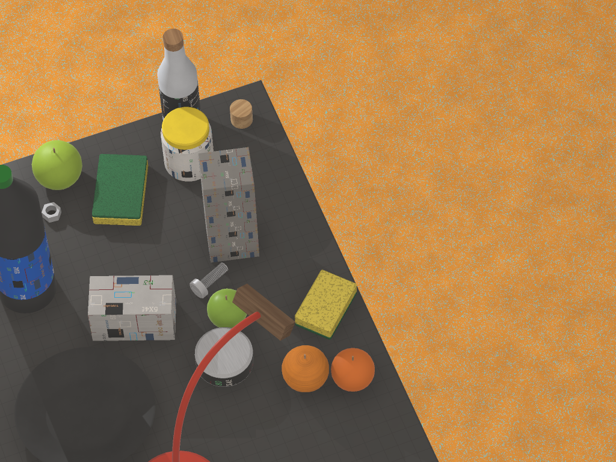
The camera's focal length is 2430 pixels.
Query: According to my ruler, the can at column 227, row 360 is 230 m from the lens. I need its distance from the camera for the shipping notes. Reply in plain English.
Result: That 230 m doesn't fit this picture. I'd estimate 3.53 m.
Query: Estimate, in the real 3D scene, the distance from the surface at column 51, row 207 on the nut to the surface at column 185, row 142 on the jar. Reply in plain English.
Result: Just about 0.24 m.
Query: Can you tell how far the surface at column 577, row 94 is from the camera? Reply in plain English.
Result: Depth: 4.64 m.
